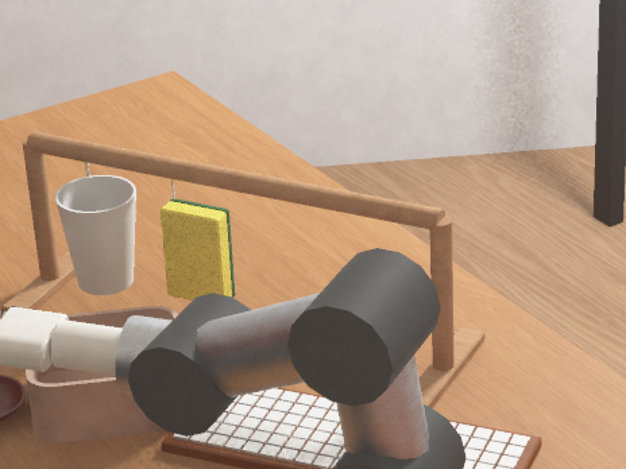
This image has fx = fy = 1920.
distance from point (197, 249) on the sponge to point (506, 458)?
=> Roughly 1.4ft
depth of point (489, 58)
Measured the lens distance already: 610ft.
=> Roughly 14.4ft. The 610ft figure must have the wrong number or unit.
